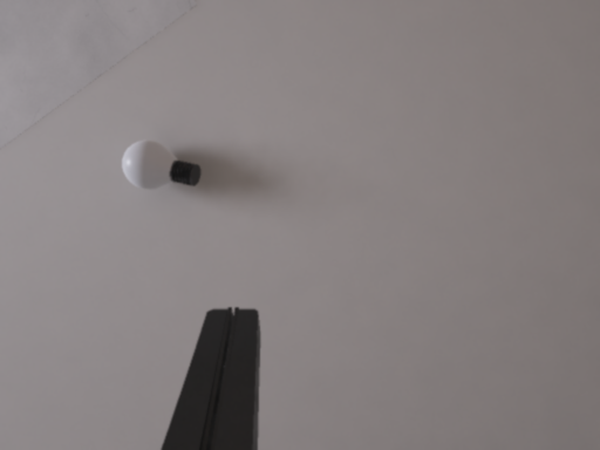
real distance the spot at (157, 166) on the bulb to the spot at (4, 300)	0.15 meters
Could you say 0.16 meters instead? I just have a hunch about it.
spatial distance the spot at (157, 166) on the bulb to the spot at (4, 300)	0.15 meters
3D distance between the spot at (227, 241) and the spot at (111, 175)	0.08 meters
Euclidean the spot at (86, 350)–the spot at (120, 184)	0.11 meters
